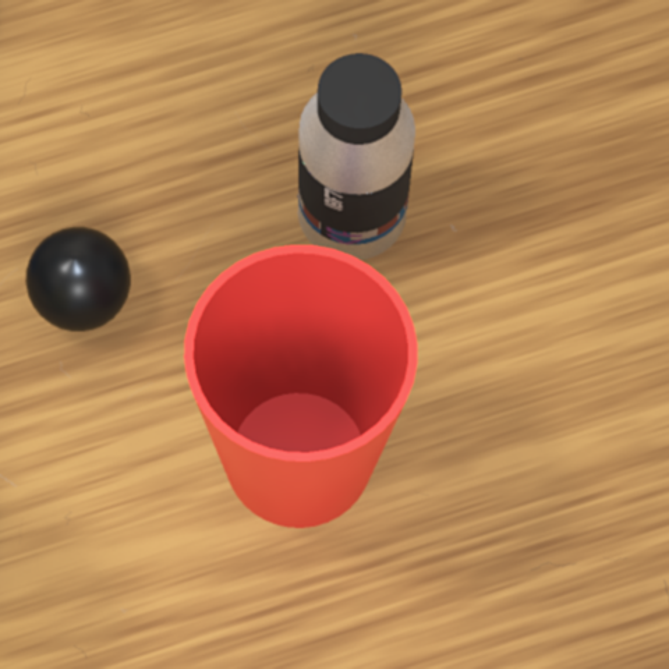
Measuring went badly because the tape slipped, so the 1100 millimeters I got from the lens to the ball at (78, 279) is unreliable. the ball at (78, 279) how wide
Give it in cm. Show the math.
Depth ≈ 97.8 cm
Edges: (25, 279), (130, 279)
Apparent size = 130 − 25 = 105 px
Focal length ≈ 2620 px
Real size = depth × apparent size / focal length = 97.8 × 105 / 2620 = 3.9 cm
